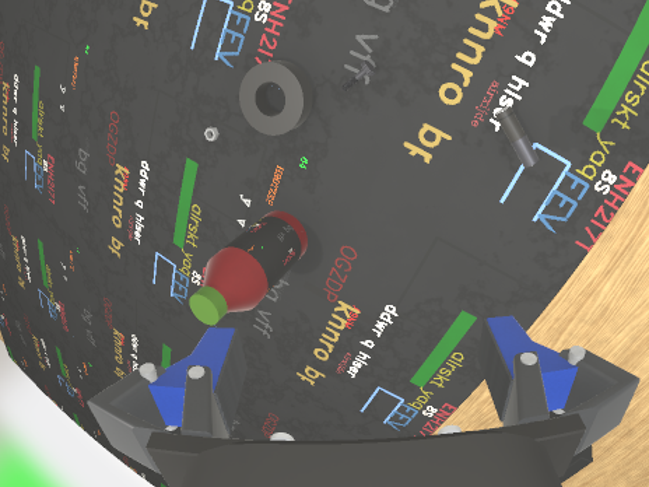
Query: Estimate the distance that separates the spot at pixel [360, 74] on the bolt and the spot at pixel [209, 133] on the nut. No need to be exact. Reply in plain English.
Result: 18 cm
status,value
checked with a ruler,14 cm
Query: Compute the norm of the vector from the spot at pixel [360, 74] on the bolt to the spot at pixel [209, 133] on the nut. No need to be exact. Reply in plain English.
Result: The stated value is 14 cm.
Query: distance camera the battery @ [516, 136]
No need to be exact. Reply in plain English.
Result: The camera is 24 cm from the battery @ [516, 136].
